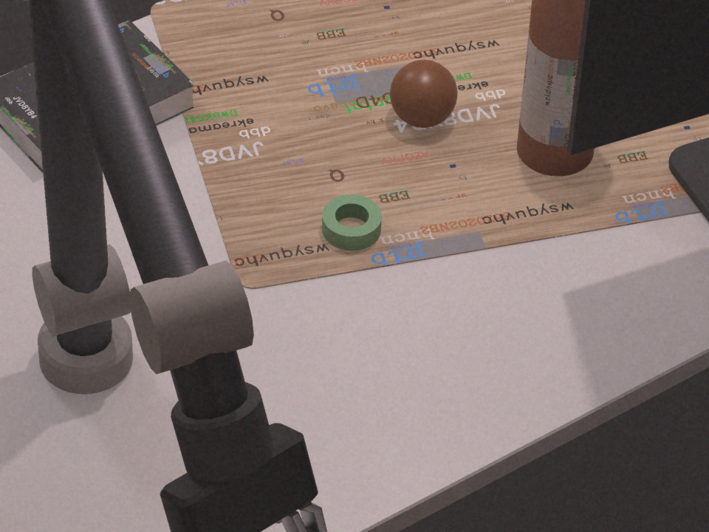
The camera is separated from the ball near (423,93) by 2.53 metres.
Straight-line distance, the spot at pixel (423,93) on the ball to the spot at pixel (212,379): 0.75 metres.
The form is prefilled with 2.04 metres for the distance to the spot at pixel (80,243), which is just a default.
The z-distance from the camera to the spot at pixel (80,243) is 2.21 metres.
